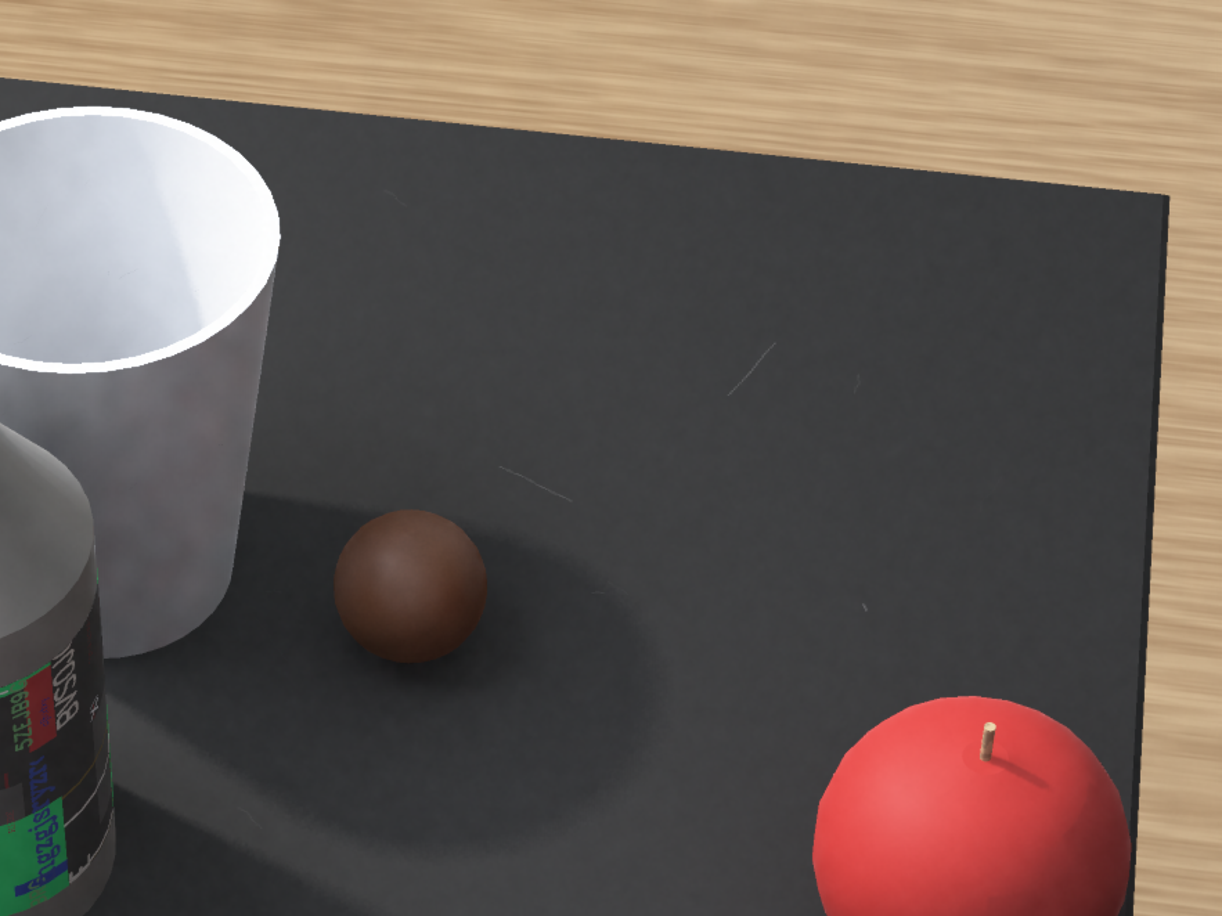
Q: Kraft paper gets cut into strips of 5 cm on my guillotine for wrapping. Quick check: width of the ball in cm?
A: Approximately 3.7 centimetres.
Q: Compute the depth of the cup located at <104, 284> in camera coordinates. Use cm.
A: The camera is 106.1 centimetres from the cup located at <104, 284>.
